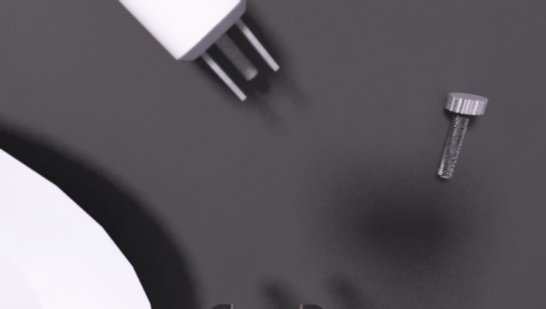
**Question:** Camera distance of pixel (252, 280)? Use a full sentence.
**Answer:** Pixel (252, 280) is at a depth of 15.3 cm.

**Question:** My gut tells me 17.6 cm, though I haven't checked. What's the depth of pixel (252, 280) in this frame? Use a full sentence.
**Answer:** Relative to the camera, pixel (252, 280) sits at a depth of 15.3 cm.

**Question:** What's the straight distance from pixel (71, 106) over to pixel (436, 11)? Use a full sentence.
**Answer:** From pixel (71, 106) to pixel (436, 11) it is 13.3 cm.

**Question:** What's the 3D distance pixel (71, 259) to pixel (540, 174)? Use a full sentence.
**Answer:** The 3D distance between pixel (71, 259) and pixel (540, 174) comes to 21.9 cm.

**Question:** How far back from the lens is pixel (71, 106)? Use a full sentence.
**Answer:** Pixel (71, 106) is at a depth of 10.5 cm.

